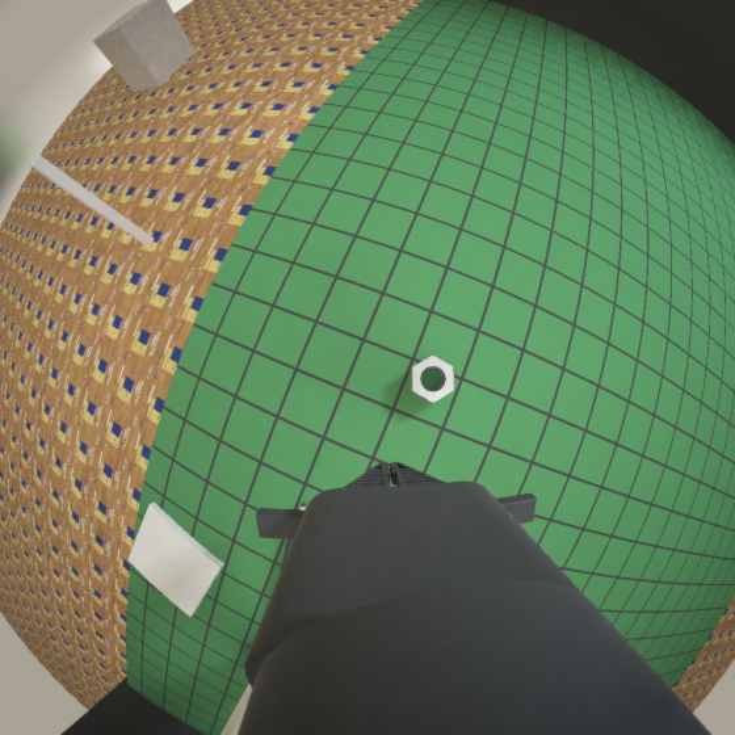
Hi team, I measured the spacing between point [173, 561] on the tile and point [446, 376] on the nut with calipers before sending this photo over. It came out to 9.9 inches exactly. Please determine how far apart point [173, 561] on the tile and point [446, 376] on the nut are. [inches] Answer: 9.9
